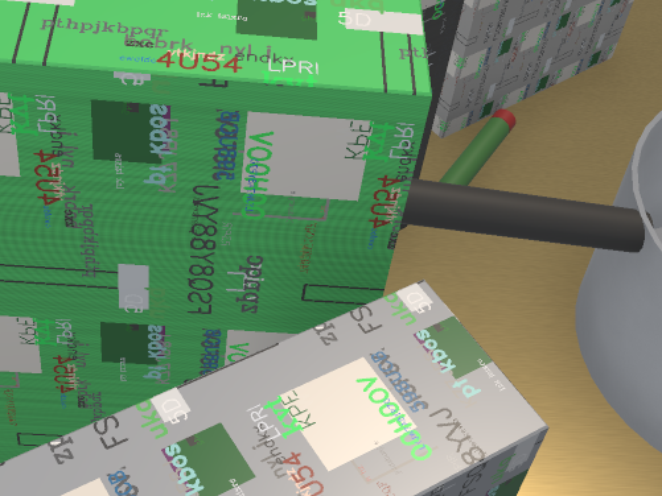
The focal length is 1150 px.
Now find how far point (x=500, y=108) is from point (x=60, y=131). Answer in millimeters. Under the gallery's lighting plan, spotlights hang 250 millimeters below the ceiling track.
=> 481 millimeters.
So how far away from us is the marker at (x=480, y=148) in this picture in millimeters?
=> 735 millimeters.
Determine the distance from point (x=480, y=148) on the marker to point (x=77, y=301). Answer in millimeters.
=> 384 millimeters.
